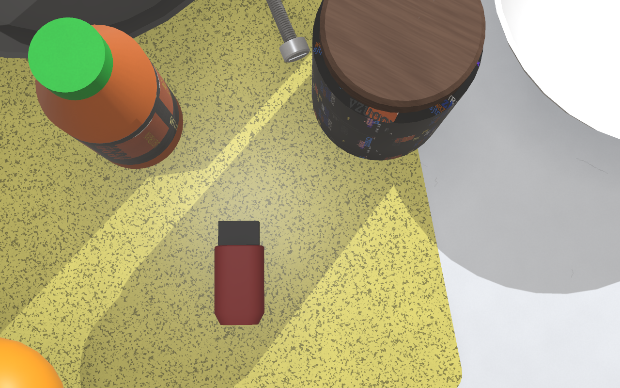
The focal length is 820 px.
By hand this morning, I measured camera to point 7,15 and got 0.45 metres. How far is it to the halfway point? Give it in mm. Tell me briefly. It works out to 225 millimeters.
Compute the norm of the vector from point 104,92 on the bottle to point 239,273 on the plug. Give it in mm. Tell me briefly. Straight line: 129 millimeters.
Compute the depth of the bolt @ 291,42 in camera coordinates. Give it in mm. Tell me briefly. The camera is 437 millimeters from the bolt @ 291,42.
